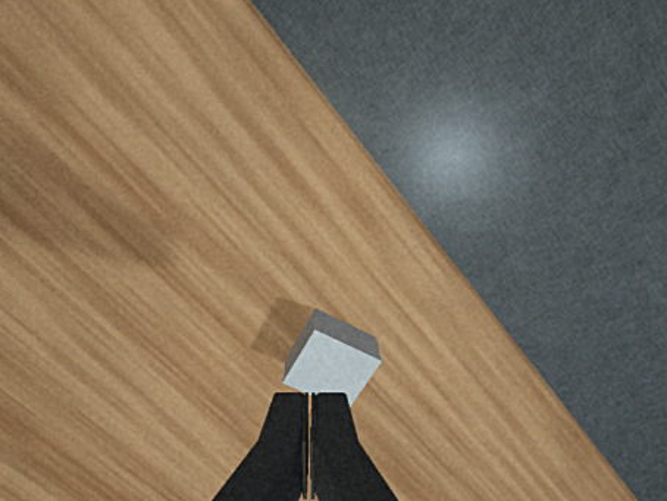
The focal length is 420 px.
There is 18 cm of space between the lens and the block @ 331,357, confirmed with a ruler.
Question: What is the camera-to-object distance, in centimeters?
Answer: 18 cm

